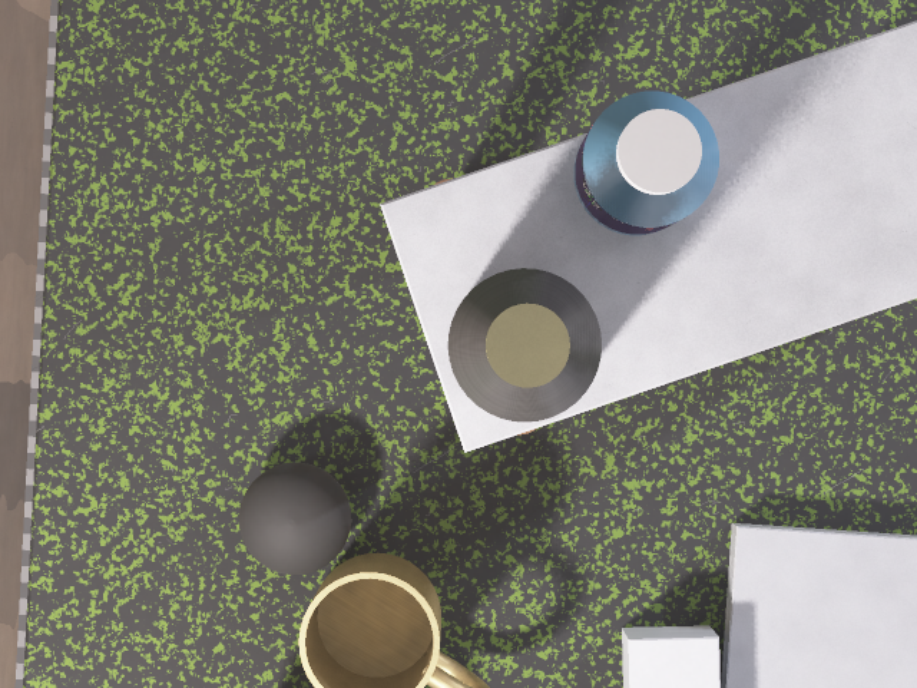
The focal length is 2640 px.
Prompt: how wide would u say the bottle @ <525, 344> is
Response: I'd put it at 0.056 m.

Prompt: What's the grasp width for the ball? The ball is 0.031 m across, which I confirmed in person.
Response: 0.031 m wide.

